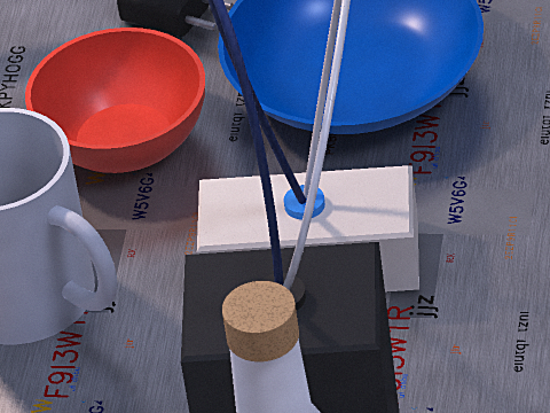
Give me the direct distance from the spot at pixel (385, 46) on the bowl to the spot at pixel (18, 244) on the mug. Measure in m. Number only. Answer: 0.28
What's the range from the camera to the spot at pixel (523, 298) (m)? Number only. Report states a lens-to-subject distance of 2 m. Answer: 2
